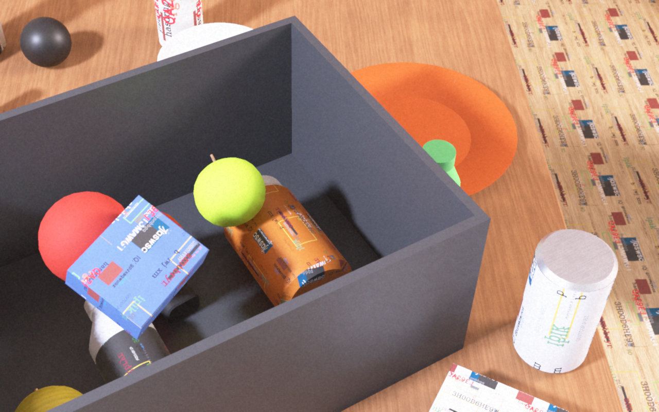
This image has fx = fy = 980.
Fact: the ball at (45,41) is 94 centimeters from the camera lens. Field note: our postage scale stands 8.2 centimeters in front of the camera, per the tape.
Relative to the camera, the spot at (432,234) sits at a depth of 71.1 centimeters.
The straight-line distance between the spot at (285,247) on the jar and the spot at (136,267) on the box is 13.7 centimeters.
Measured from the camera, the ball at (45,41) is 94 centimeters away.
